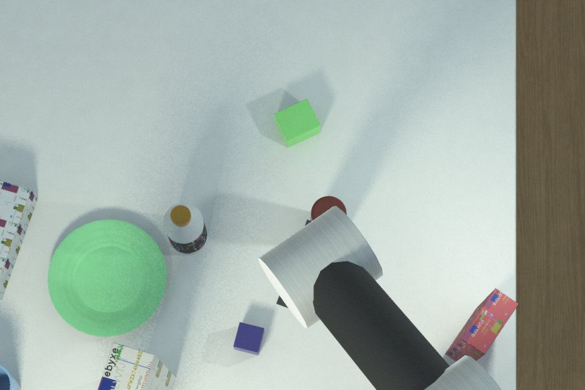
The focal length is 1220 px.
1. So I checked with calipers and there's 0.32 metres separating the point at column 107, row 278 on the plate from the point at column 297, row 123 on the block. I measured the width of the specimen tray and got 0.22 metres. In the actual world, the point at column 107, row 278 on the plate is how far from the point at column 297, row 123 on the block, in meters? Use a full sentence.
From the point at column 107, row 278 on the plate to the point at column 297, row 123 on the block it is 0.32 metres.
